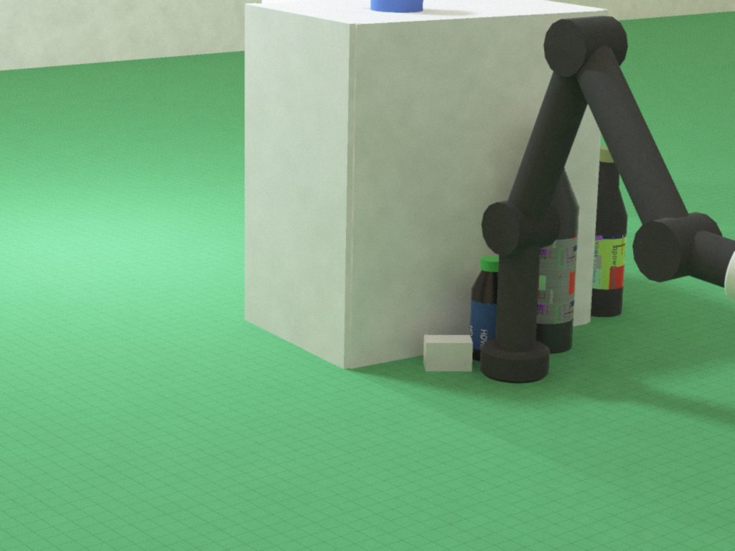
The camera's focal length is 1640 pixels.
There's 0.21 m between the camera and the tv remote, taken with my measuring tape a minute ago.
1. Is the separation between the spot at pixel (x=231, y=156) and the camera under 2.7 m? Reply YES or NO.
NO
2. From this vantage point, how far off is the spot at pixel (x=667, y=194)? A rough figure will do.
1.7 m
